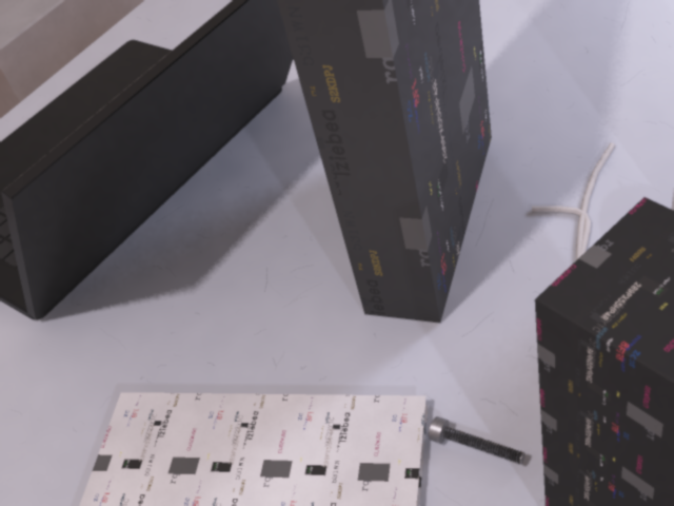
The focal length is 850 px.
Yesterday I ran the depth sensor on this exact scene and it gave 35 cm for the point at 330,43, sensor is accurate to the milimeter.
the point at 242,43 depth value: 51 cm
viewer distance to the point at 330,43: 35 cm
